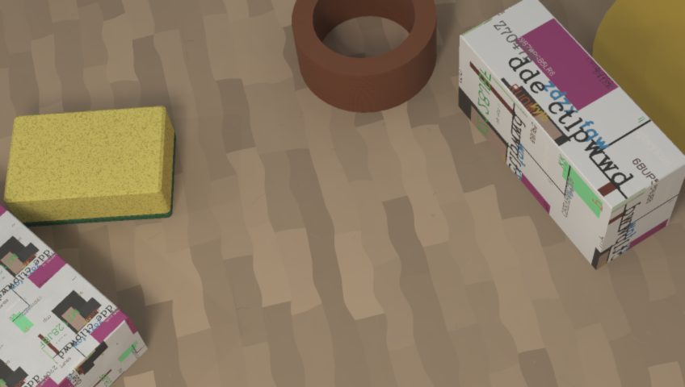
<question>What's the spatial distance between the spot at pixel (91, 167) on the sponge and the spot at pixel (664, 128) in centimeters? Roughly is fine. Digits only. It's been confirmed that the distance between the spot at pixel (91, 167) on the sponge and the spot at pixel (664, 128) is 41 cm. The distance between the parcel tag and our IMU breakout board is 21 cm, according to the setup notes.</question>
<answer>41</answer>
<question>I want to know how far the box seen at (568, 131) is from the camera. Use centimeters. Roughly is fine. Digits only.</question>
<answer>74</answer>
